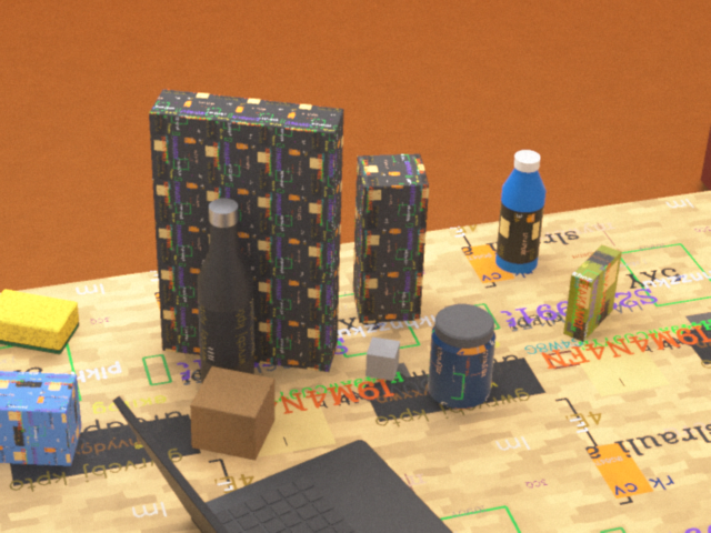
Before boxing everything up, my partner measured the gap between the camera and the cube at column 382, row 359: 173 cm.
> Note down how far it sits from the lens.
173 cm
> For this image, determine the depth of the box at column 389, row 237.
~176 cm
